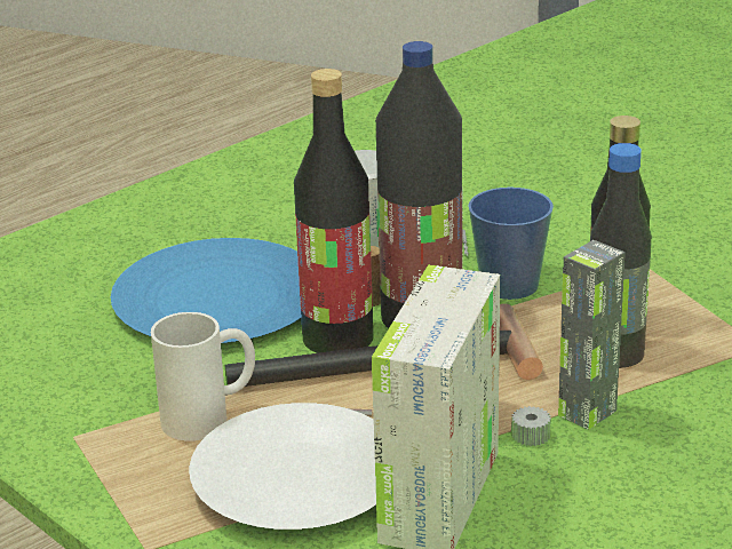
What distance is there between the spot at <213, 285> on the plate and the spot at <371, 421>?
Straight line: 0.35 m.

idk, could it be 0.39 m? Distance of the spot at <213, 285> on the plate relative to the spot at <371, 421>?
My estimate is 0.35 m.

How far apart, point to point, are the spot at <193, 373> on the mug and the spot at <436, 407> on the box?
Just about 0.3 m.

